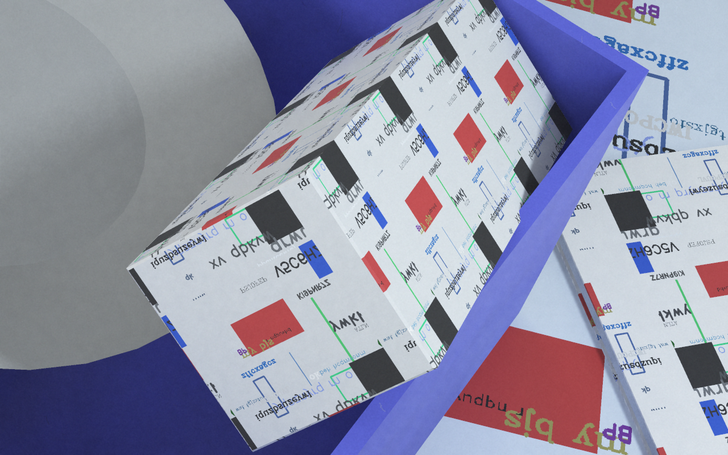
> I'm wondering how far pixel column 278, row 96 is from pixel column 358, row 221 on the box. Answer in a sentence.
Measured point to point, pixel column 358, row 221 on the box and pixel column 278, row 96 are 277mm apart.
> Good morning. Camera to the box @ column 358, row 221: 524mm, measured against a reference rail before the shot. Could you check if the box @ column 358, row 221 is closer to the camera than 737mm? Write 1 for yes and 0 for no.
1
